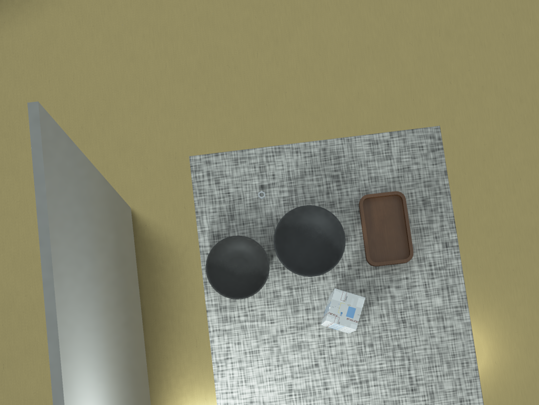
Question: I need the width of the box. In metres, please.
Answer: The box has a width of 0.07 metres.

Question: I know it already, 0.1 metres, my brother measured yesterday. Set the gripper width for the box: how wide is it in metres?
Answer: The physical width of the box comes out to 0.1 metres.

